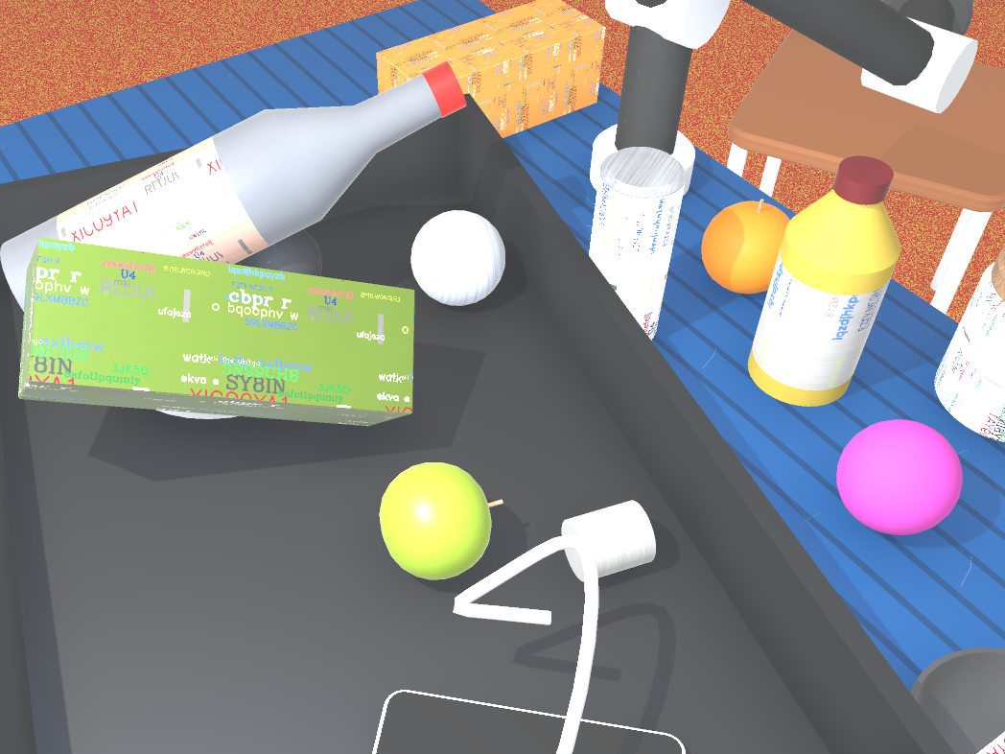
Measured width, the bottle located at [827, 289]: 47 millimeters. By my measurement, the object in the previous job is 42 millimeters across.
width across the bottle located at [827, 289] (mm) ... 47
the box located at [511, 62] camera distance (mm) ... 625
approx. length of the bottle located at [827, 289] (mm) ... 117
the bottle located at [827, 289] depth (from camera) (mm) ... 452
